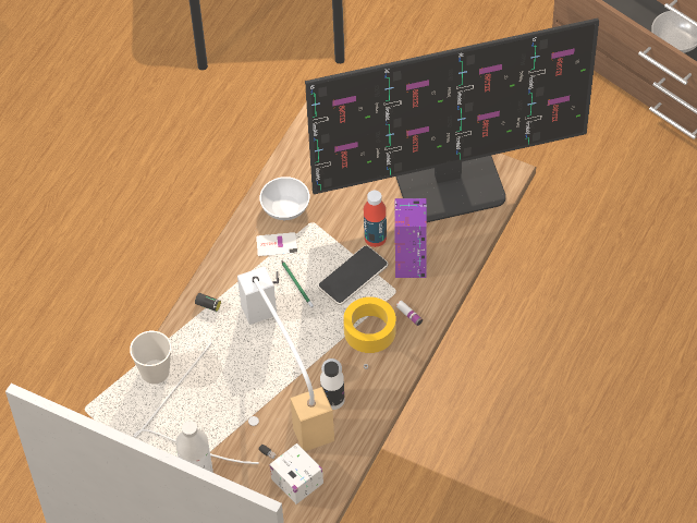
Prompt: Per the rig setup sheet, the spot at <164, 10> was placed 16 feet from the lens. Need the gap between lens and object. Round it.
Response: 16 feet

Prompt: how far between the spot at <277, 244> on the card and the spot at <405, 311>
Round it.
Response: approx. 1 foot

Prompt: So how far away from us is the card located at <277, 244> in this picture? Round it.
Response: approx. 12 feet

